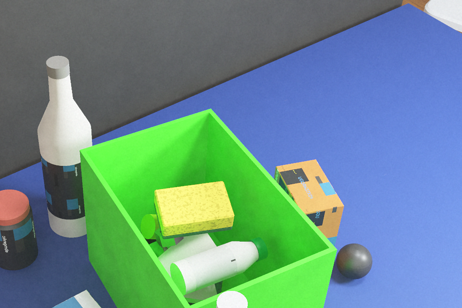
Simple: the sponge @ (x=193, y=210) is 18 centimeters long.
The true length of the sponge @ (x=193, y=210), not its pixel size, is 18 centimeters.
